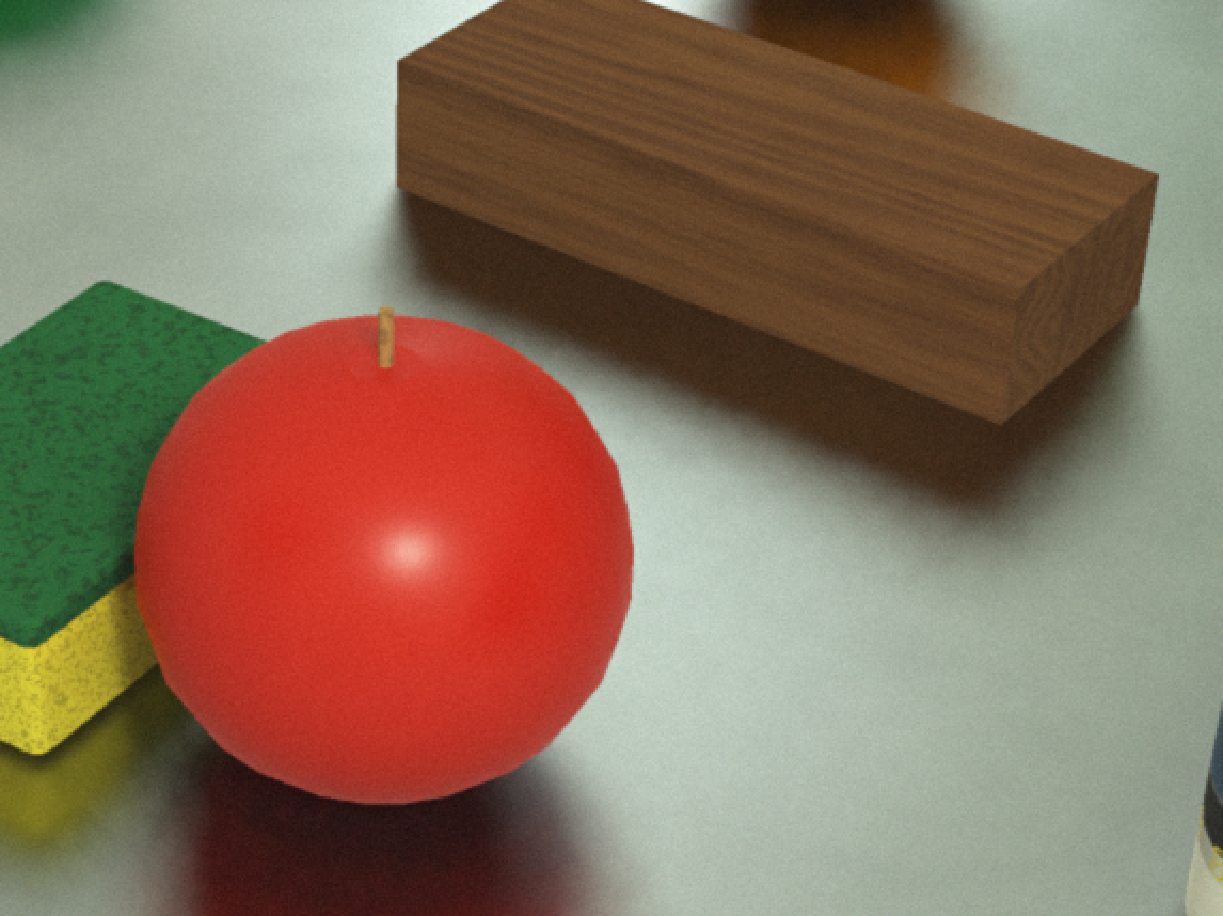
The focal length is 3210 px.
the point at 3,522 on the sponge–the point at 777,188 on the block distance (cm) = 18.9
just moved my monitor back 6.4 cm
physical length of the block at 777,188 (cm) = 16.6
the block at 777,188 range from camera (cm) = 66.3
